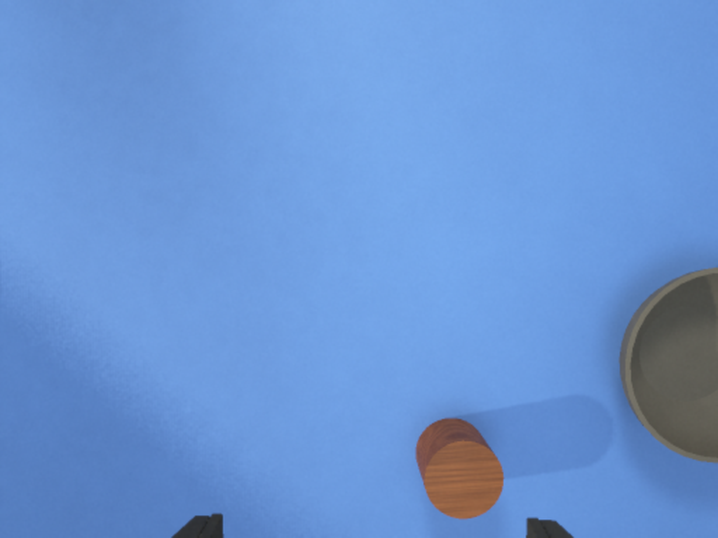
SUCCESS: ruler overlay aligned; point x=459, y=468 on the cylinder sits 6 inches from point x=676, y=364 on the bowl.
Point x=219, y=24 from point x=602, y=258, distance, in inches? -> 10.6 inches.
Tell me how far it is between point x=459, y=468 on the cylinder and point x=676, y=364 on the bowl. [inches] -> 6 inches.
